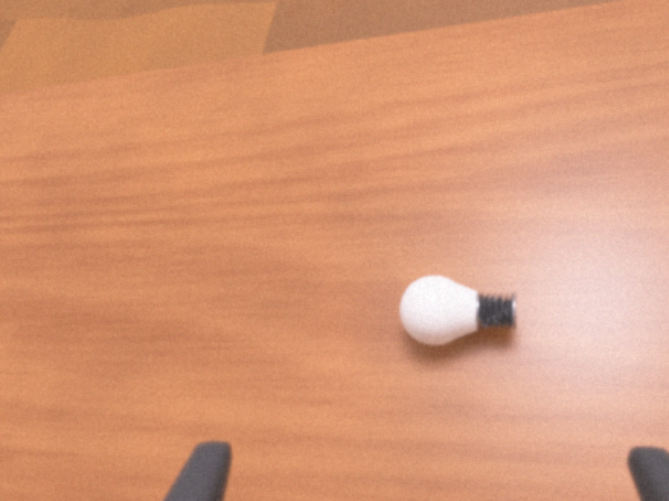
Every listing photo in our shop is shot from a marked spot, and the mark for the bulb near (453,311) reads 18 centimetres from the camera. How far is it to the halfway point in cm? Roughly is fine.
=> 9 centimetres
